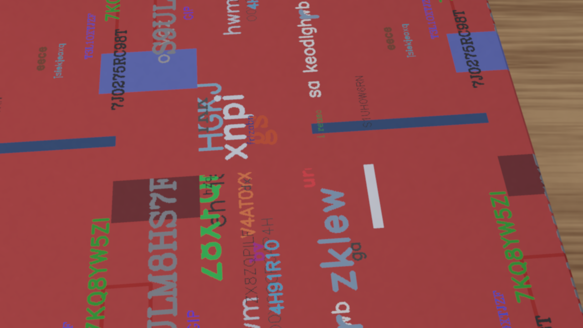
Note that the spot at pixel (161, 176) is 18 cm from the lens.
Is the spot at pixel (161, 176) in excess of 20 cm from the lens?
no
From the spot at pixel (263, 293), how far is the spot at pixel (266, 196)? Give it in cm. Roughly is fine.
2
